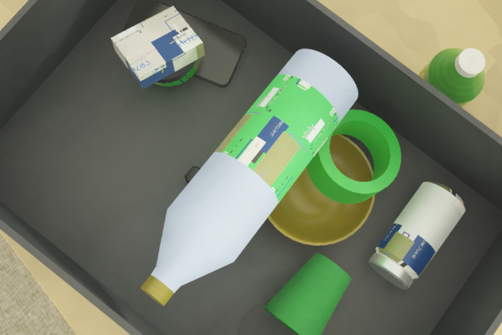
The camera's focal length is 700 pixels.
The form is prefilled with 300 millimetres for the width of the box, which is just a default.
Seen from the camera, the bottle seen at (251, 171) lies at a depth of 706 millimetres.
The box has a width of 90 millimetres.
